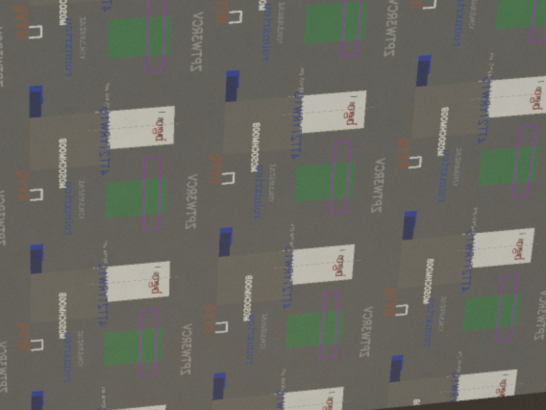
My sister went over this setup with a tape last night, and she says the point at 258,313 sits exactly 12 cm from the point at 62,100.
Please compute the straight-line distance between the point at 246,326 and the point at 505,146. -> From the point at 246,326 to the point at 505,146 it is 11.2 cm.
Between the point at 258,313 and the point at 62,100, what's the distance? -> The vector from the point at 258,313 to the point at 62,100 has a length of 12 cm.
